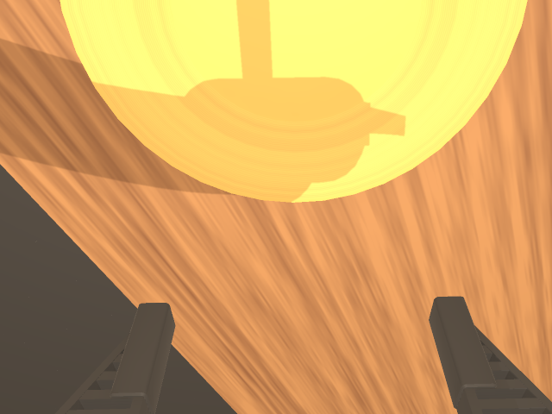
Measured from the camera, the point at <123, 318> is 1.65 metres away.
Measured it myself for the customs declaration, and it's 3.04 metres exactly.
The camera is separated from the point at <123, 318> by 3.04 metres.
